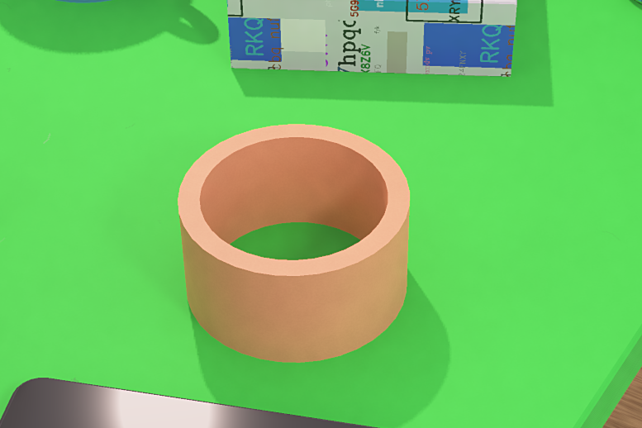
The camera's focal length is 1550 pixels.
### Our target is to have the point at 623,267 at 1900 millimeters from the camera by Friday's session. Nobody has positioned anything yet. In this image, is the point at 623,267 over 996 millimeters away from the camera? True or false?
false

